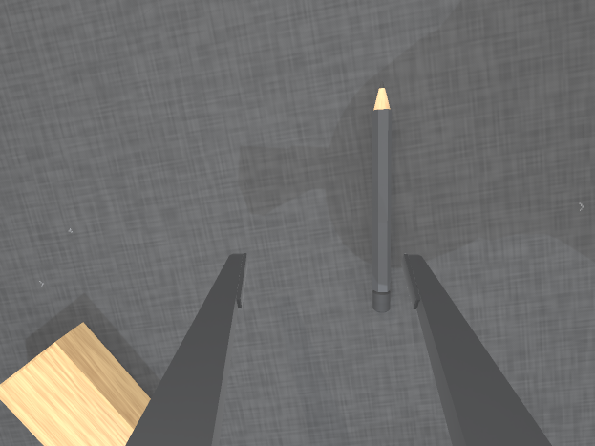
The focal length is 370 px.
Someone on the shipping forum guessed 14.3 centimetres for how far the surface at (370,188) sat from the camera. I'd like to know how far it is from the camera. 15.9 centimetres
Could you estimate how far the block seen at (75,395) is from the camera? 16.4 centimetres
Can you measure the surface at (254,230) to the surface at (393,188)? 6.3 centimetres
